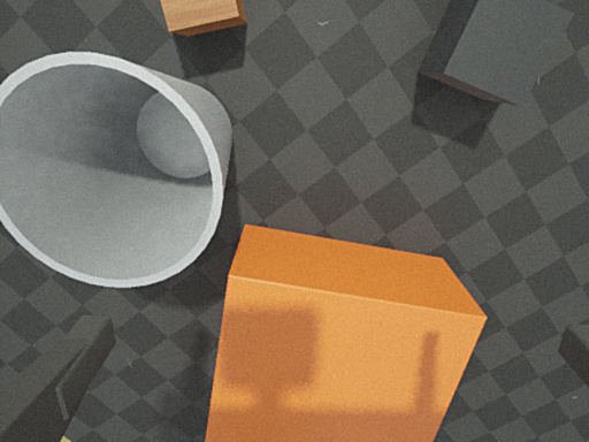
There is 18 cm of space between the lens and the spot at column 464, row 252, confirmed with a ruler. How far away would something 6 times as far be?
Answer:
It works out to 108 cm.
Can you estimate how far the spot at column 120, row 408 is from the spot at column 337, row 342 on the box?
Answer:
I get 14.6 cm.
